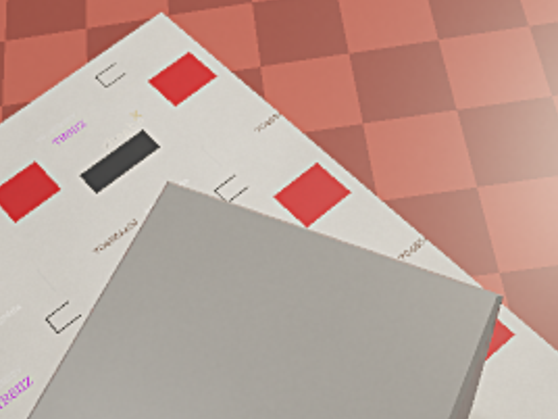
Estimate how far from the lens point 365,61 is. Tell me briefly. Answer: The distance between the lens and point 365,61 is 0.292 m.
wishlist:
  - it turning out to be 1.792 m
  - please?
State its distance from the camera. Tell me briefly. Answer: The depth at point 365,61 is 0.292 m.
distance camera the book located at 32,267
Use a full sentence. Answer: Along the camera's viewing axis, the book located at 32,267 is 0.233 m out.
